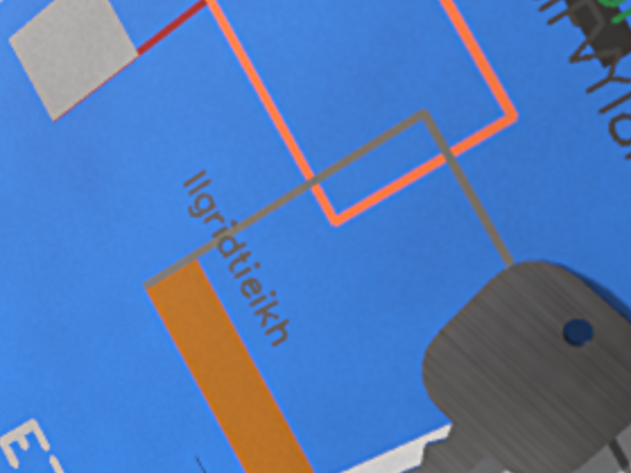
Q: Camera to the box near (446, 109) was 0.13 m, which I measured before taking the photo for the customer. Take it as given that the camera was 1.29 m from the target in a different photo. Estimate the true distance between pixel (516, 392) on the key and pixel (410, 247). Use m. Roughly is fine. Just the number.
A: 0.02
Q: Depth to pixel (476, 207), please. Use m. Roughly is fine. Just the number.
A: 0.13
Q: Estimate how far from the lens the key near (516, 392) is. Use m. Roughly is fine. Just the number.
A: 0.13
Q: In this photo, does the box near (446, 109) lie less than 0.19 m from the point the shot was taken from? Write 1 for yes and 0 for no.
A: 1
